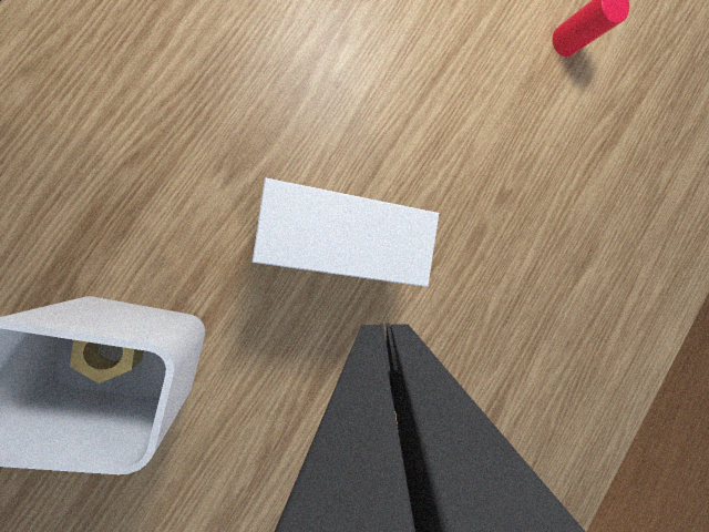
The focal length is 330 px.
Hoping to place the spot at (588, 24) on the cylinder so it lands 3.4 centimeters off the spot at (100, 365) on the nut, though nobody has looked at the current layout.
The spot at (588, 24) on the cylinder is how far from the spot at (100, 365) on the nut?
50.2 centimeters.
